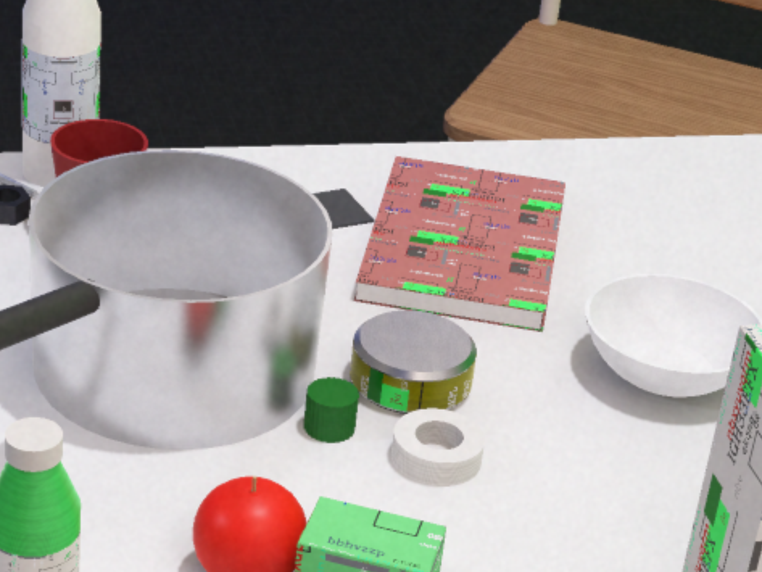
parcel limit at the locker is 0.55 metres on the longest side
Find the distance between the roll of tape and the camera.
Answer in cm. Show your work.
True size ≈ 5.9 cm
Edges: (392, 447), (482, 447)
Apparent size = 482 − 392 = 90 px
Focal length ≈ 1940 px
Distance from the camera = focal length × true size / apparent size = 1940 × 5.9 / 90 = 127.2 cm
